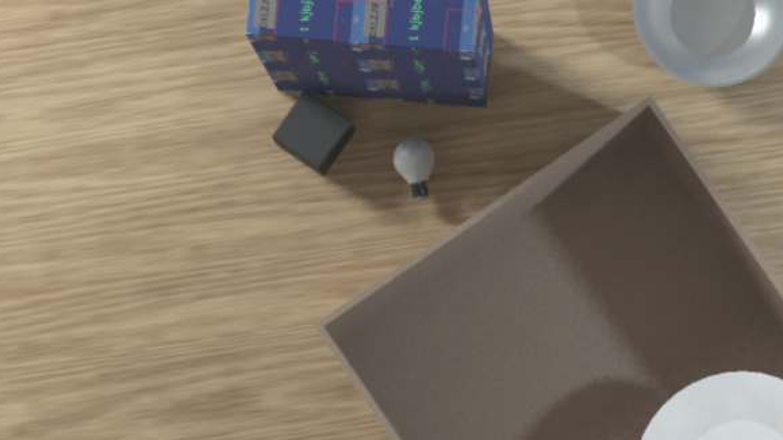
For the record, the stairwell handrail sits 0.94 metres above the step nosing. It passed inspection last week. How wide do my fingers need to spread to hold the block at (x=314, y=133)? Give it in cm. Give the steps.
Depth ≈ 236.5 cm
Edges: (287, 115), (340, 151)
Span in the image = √((340 - 287)² + (151 - 115)²) = 64 px
Focal length ≈ 3100 px
Real span = depth · span in the image / focal length = 236.5 · 64 / 3100 = 4.9 cm
